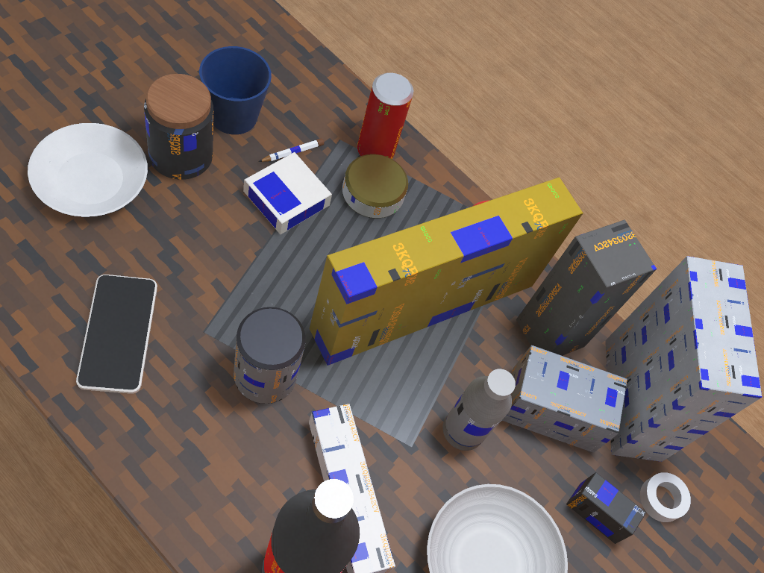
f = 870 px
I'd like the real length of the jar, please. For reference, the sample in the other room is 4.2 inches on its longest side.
Probably 5.3 inches.
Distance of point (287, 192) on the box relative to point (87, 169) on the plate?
That's roughly 10.1 inches.
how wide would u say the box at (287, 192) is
Something like 3.4 inches.
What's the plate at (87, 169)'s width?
My estimate is 5.6 inches.
